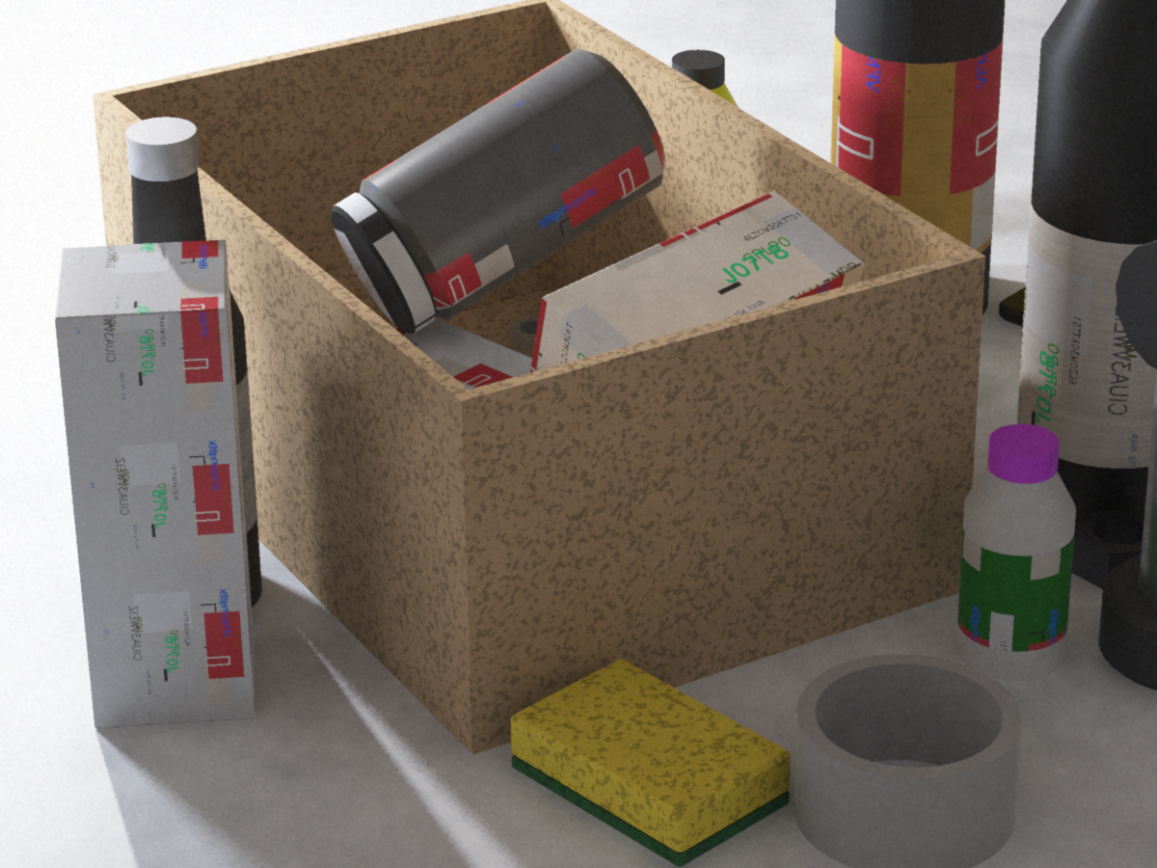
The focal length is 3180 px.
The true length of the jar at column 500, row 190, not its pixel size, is 0.15 m.
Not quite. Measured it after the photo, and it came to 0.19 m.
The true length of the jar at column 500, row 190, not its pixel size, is 0.19 m.
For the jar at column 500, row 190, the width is 0.09 m.
